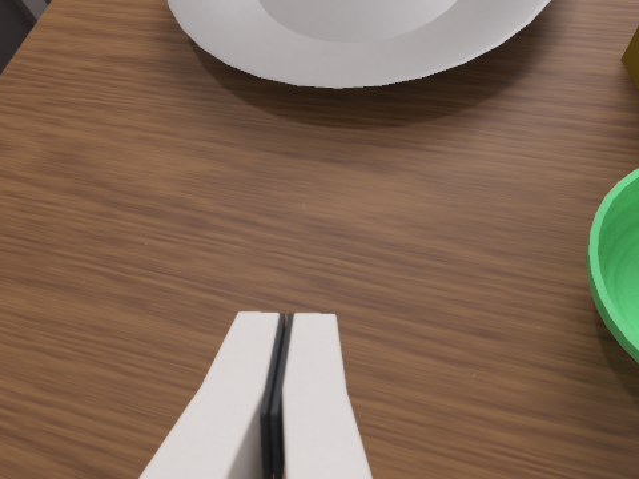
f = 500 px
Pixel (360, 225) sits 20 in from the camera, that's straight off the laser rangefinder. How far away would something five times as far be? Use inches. 100 in
